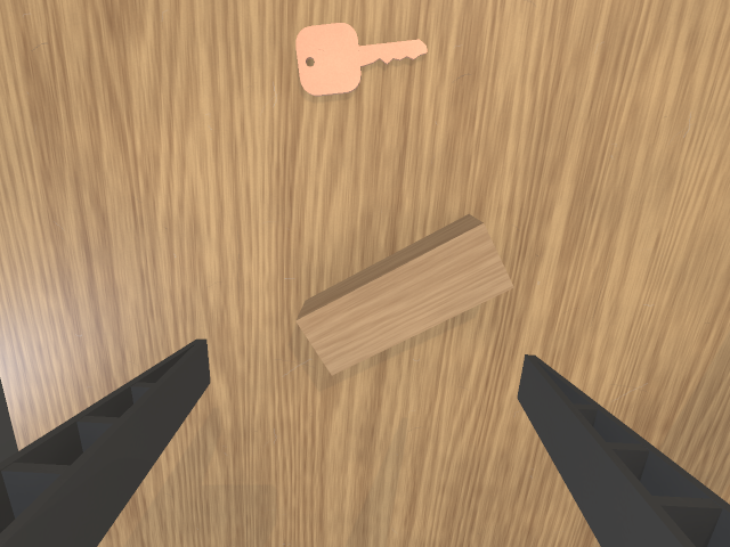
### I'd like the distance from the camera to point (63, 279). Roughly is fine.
21 centimeters.

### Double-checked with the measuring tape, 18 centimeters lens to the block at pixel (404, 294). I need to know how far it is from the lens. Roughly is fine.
18 centimeters.

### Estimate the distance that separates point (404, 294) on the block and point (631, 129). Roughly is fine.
13 centimeters.

